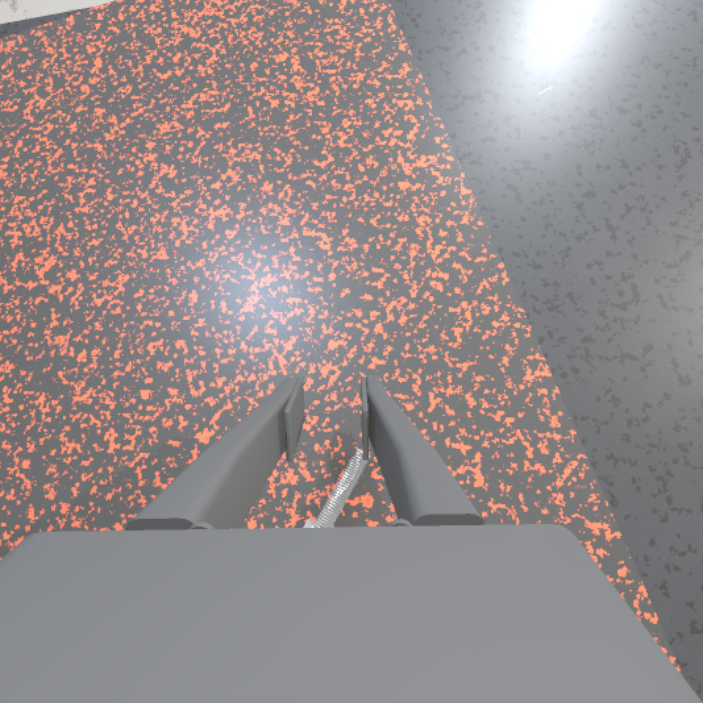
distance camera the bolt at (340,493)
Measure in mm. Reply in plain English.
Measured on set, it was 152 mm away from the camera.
Using the given value, 152 mm.

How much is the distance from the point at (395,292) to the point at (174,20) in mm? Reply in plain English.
Straight line: 199 mm.

